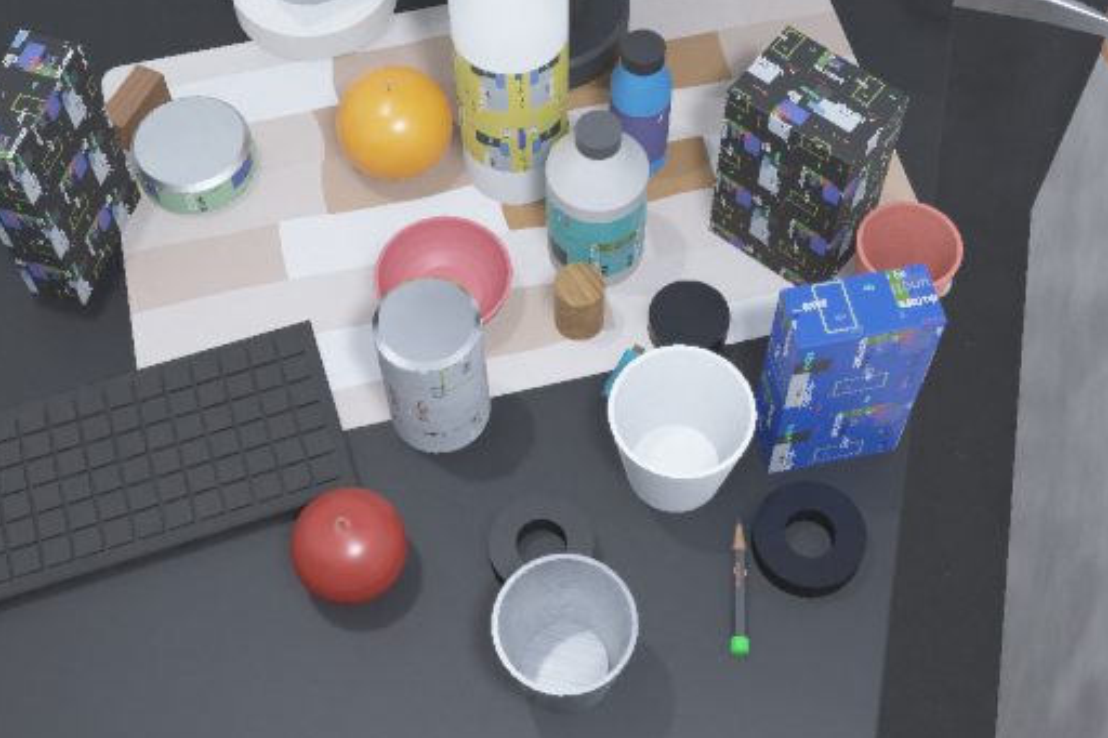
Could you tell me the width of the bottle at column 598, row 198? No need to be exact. 6 centimetres.
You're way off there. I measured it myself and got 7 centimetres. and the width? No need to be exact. 7 centimetres.
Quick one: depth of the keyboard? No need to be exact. 111 centimetres.
